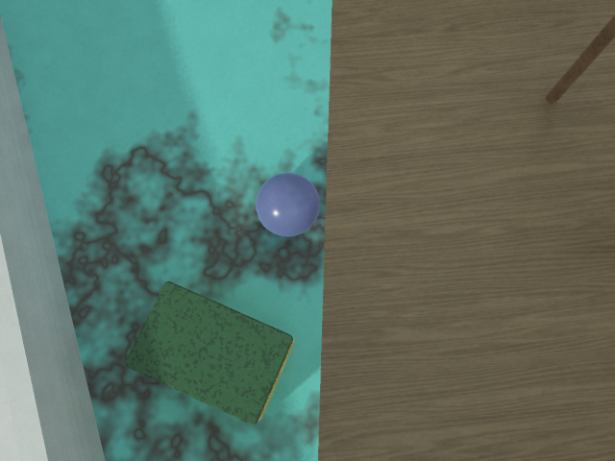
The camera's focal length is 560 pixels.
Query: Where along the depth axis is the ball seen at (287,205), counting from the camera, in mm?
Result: 352 millimetres
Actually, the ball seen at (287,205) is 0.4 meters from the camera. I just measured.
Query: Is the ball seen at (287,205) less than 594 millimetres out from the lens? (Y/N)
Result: Y
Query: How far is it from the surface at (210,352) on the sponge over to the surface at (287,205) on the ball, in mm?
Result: 115 millimetres
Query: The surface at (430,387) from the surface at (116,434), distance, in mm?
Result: 1016 millimetres
